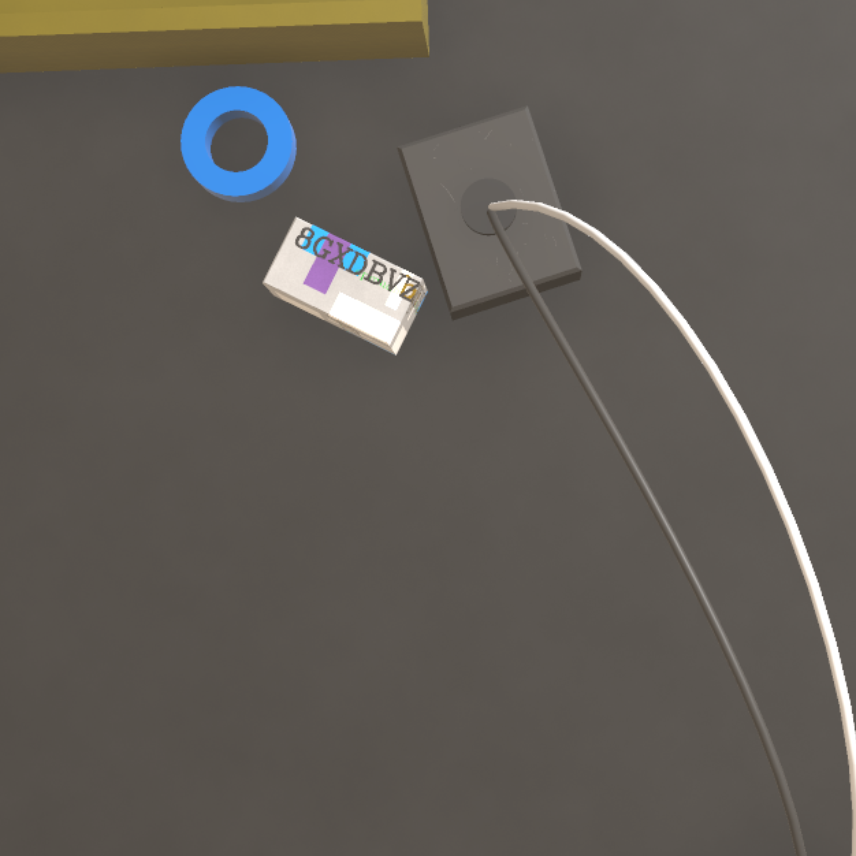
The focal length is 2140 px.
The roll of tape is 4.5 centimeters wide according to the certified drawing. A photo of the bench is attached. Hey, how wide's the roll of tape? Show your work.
Physical span ≈ 4.5 cm (your figure)
Answer: 4.5 cm
